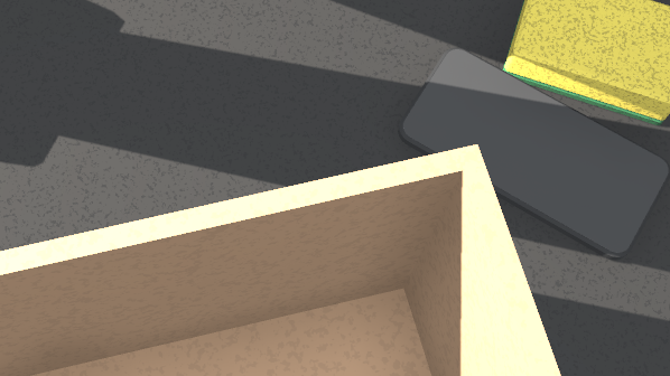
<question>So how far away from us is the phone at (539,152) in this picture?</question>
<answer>about 76.5 centimetres</answer>
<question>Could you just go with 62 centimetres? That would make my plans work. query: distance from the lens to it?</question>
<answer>about 76.5 centimetres</answer>
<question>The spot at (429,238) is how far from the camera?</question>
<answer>about 65.7 centimetres</answer>
